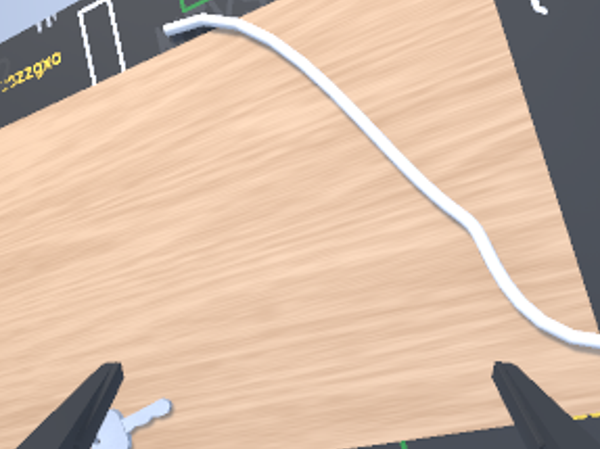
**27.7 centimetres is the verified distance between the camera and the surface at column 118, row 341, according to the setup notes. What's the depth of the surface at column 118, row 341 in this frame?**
27.7 centimetres.

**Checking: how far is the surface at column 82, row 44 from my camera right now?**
About 30.3 centimetres.

